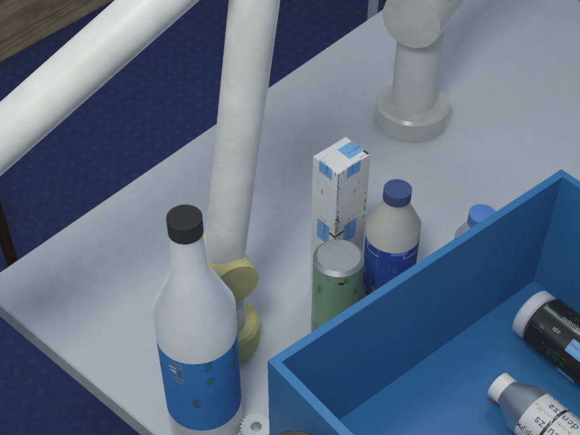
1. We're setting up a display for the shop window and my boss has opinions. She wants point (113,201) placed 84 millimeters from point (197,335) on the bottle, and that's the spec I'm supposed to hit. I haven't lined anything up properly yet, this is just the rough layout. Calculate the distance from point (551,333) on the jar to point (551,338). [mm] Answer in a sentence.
My estimate is 5 millimeters.
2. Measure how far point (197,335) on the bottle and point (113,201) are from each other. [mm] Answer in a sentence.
They're about 436 millimeters apart.
